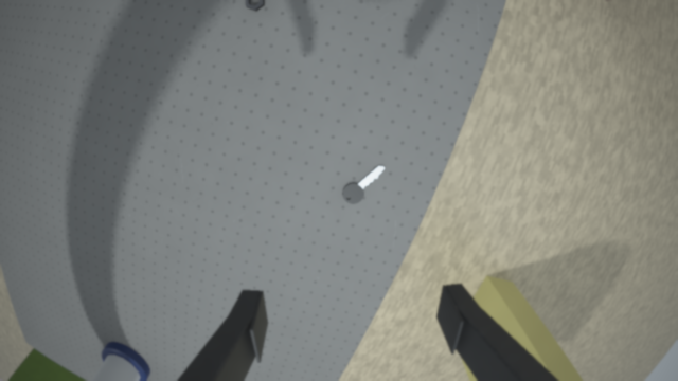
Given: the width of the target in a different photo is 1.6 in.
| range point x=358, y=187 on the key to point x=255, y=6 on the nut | 7.7 in. |
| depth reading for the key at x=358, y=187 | 12.4 in. |
